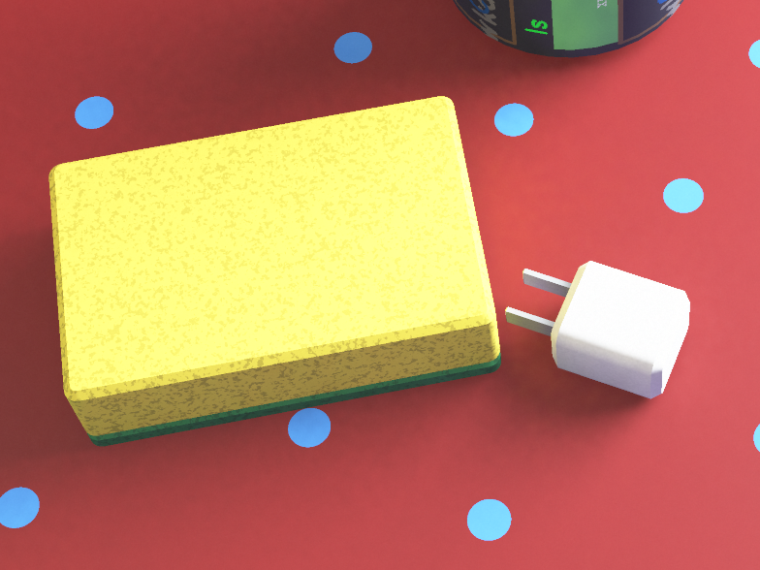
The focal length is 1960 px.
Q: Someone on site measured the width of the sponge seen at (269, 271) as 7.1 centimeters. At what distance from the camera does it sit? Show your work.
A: Physical span = 7.1 cm (from the question)
Opposite edges: (238, 132), (290, 410)
Span in pixels = √((290 − 238)² + (410 − 132)²) = 283 px
Distance from the camera = focal length × physical span / span in pixels = 1960 × 7.1 / 283 = 49.2 cm
